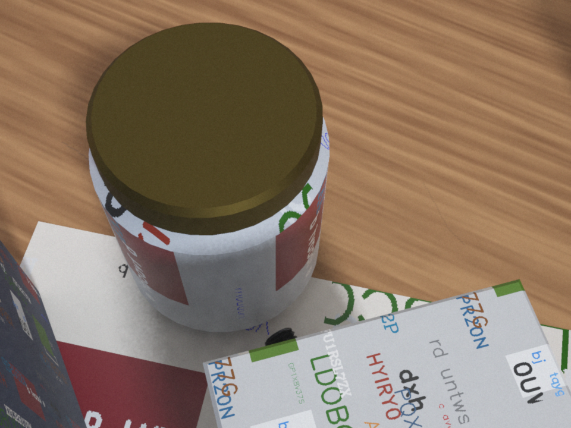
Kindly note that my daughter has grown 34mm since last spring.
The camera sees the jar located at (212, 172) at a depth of 213mm.
